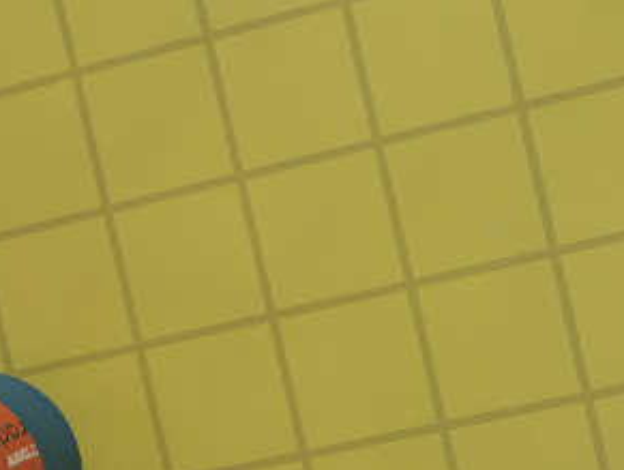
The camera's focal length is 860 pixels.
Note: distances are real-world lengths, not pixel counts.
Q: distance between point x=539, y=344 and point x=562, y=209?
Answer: 0.028 m.
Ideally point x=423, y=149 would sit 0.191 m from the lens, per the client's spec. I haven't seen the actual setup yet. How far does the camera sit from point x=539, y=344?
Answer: 0.17 m.
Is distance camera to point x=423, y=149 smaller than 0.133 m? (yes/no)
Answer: No.
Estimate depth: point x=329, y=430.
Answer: 0.179 m.
